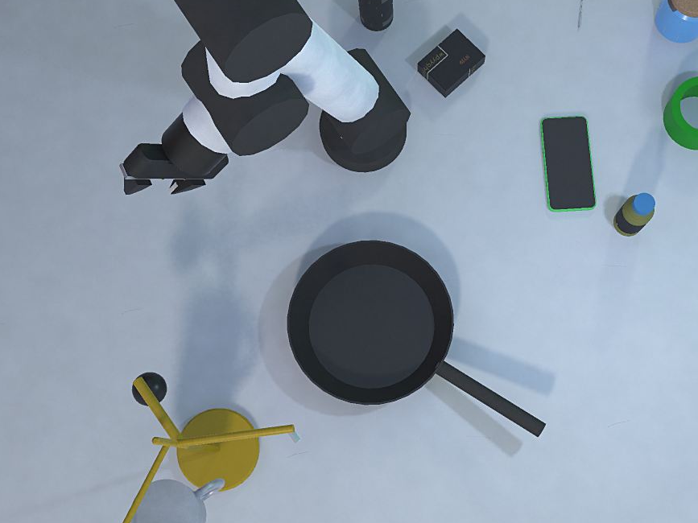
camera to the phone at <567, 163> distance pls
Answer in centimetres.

140.1

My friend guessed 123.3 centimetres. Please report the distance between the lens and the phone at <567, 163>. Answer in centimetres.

140.1

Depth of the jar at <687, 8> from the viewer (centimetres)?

135.3

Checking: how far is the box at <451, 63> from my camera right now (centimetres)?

142.8

